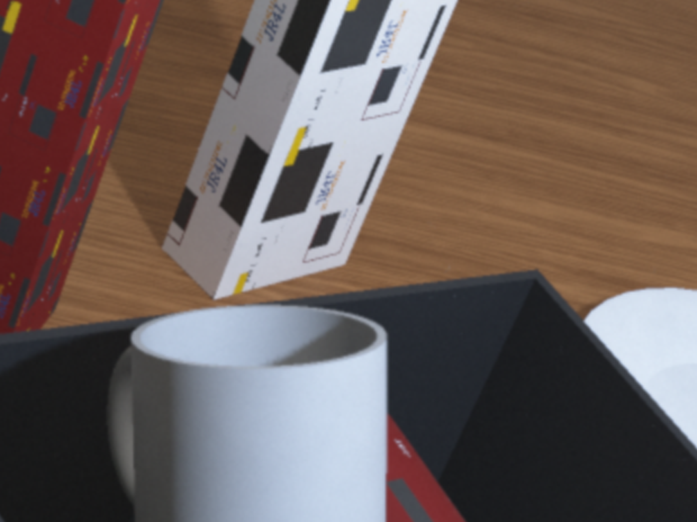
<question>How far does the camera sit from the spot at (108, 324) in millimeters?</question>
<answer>962</answer>
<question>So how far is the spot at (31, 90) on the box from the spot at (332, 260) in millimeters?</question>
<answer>264</answer>
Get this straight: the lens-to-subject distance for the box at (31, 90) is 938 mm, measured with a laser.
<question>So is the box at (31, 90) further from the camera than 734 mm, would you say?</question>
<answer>Yes</answer>
